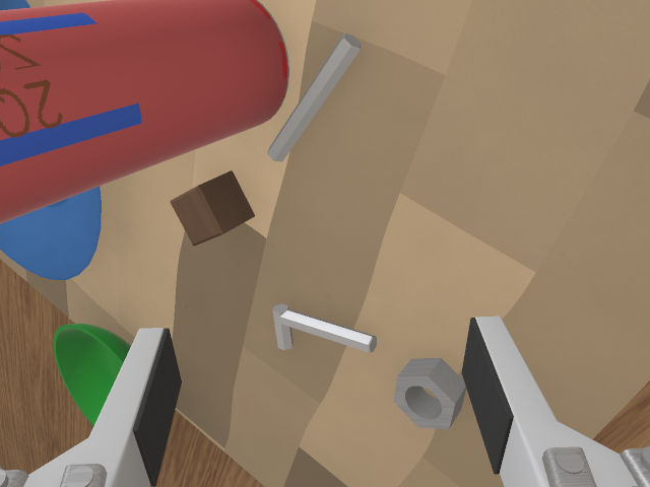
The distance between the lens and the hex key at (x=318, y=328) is 25.4 centimeters.
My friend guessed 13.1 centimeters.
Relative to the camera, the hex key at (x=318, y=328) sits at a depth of 25.4 centimeters.
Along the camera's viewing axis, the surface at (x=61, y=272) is 35.1 centimeters out.
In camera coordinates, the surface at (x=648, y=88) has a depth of 15 centimeters.
